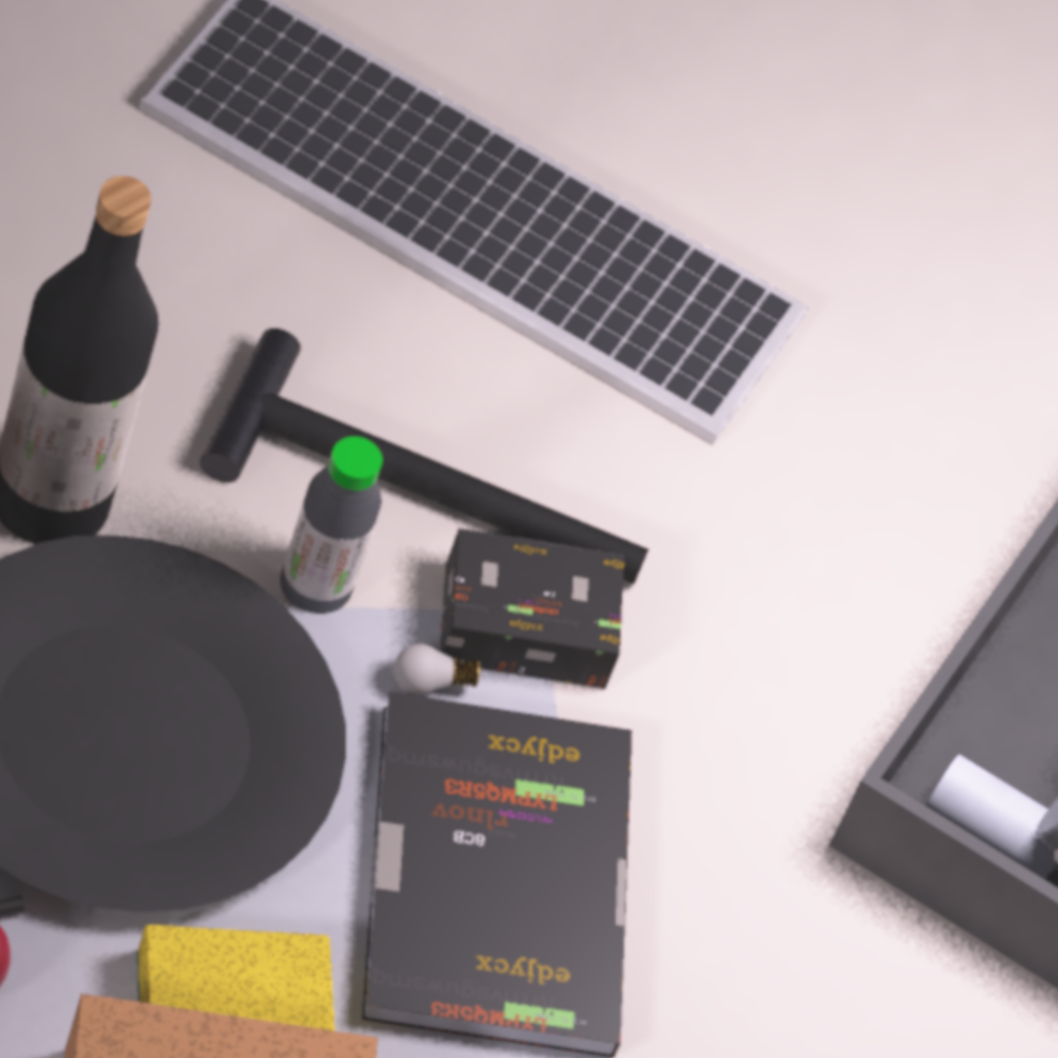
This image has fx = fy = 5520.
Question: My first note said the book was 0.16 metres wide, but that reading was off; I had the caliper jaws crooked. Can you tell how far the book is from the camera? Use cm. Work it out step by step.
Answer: True size: about 15.4 cm
Edge pixels: (372, 865), (626, 883)
Size in pixels = sqrt((626 - 372)^2 + (883 - 865)^2) = 255 px
Distance from the camera = focal length * true size / size in pixels = 5520 * 15.4 / 255 = 333.4 cm
